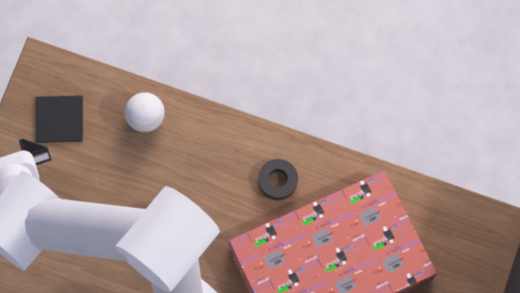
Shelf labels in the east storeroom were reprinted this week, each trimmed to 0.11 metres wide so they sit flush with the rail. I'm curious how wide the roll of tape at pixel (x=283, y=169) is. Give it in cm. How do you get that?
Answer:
Distance from the camera ≈ 266.3 cm
Edges: (258, 179), (297, 179)
Span in pixels = 297 − 258 = 39 px
Focal length ≈ 1590 px
True span = distance from the camera × span in pixels ÷ focal length = 266.3 × 39 ÷ 1590 = 6.5 cm
